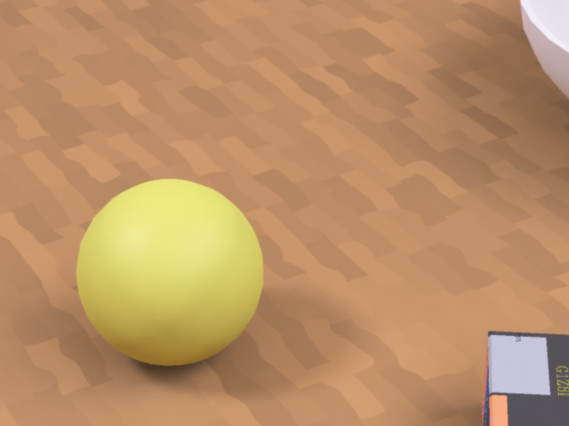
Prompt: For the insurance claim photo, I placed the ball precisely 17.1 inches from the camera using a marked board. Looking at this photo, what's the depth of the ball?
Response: 17.1 inches.

